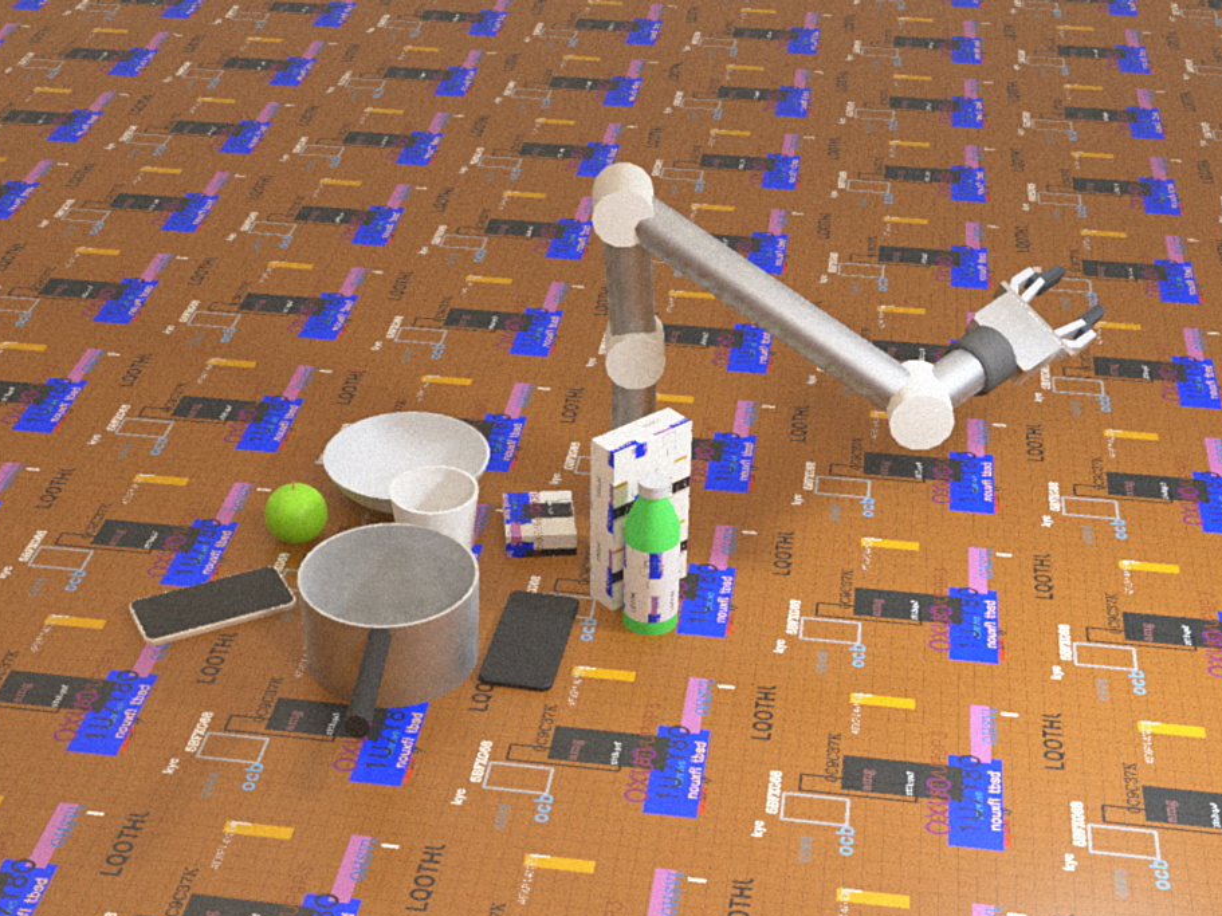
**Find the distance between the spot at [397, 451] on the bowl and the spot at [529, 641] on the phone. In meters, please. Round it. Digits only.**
0.4

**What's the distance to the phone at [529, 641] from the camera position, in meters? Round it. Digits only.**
2

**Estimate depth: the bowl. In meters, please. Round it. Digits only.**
2.2

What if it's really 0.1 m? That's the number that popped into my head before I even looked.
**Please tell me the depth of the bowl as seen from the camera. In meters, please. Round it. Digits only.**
2.2

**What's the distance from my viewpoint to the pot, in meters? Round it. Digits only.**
2

